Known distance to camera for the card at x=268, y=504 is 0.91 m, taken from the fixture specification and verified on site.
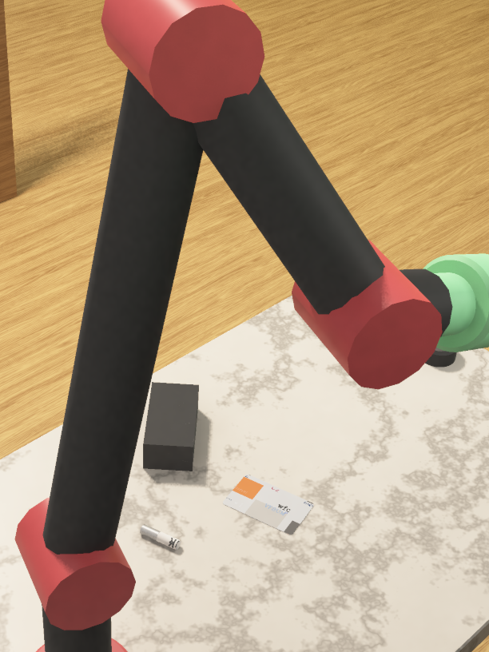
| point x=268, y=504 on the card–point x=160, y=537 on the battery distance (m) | 0.093 |
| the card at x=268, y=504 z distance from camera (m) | 0.91 |
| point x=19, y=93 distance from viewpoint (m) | 2.578 |
